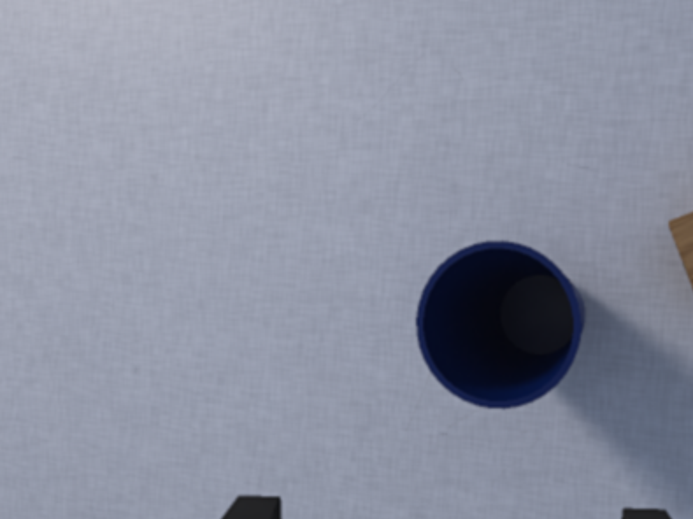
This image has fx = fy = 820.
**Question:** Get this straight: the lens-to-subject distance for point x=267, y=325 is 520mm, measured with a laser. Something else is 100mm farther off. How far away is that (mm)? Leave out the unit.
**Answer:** 620

